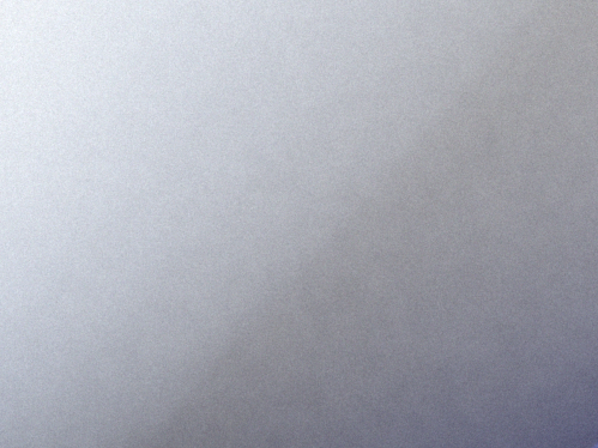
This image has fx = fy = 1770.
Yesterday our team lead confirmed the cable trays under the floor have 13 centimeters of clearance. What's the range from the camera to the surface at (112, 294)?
I'd estimate 13.8 centimeters.
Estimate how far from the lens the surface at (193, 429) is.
The camera is 14 centimeters from the surface at (193, 429).
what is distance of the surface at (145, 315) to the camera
Around 13.8 centimeters.
